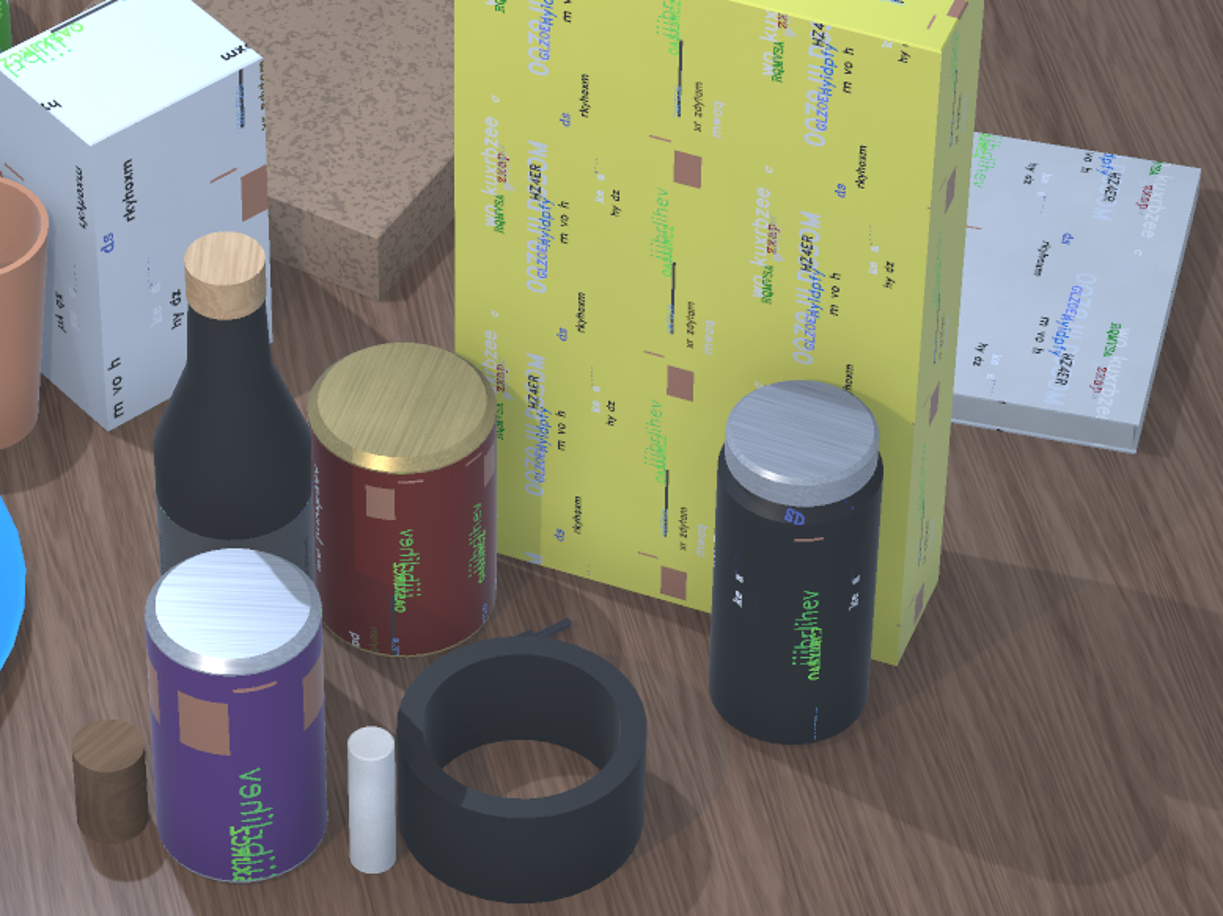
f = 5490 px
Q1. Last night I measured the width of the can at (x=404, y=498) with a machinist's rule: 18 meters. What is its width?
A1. 18 meters can't be right. It looks like about 0.07 meters.

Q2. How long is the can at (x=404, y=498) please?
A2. 0.13 meters

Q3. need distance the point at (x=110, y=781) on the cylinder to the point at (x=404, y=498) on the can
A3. 0.16 meters

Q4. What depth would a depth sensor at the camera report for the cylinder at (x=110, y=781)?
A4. 2.09 meters

